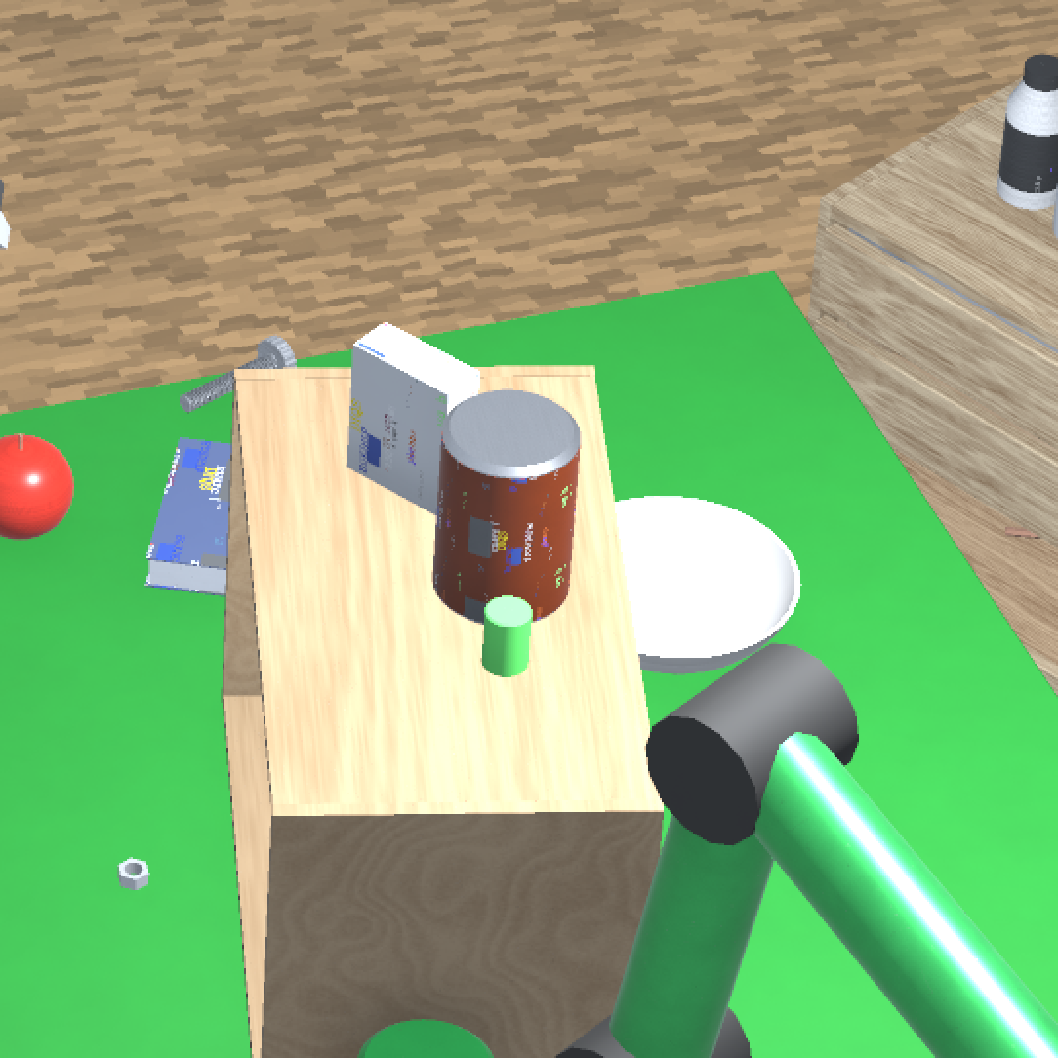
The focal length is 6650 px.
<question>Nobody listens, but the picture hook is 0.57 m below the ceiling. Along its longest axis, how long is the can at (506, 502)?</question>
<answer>0.11 m</answer>
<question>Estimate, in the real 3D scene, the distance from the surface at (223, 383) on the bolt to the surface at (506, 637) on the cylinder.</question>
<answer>0.61 m</answer>
